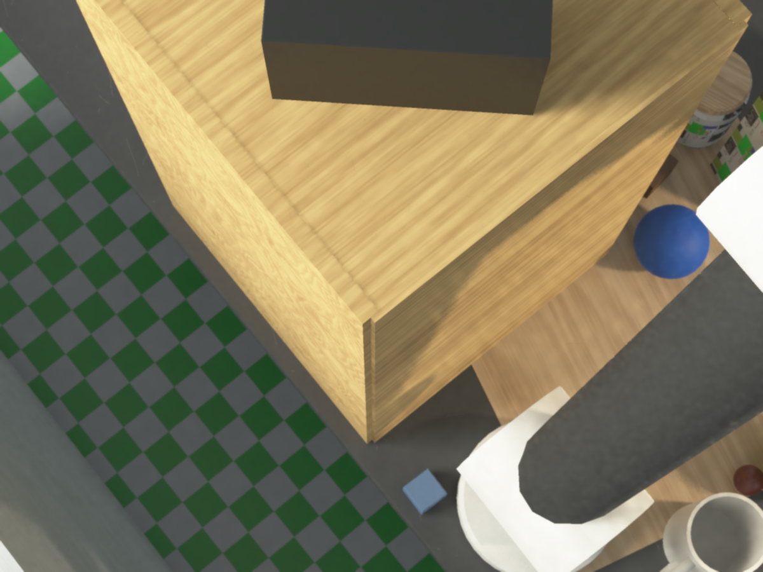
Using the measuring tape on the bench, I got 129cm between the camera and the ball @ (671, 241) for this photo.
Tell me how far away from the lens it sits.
129cm.

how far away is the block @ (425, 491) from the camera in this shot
That's 128cm.

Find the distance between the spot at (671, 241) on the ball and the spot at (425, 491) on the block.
30cm

